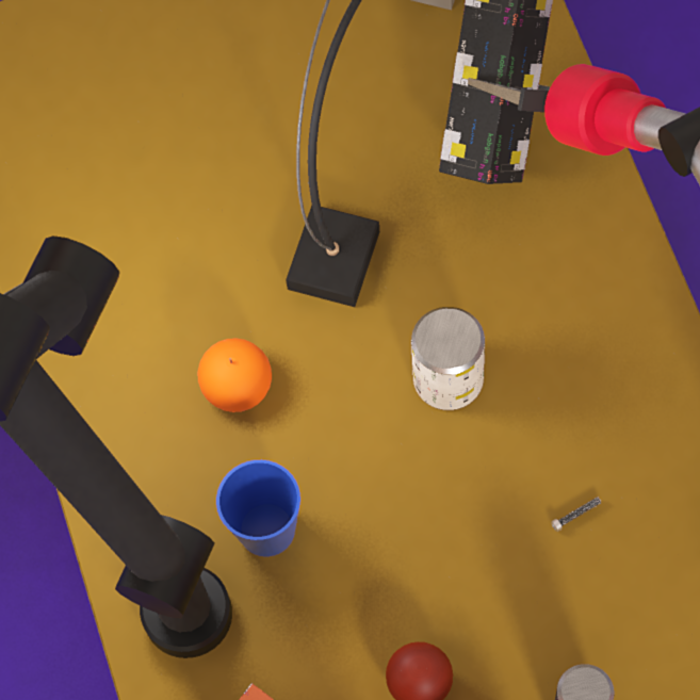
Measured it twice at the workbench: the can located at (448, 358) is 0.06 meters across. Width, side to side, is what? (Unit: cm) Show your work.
True size = 6.0 cm (from the question)
So the width is 6.0 cm.
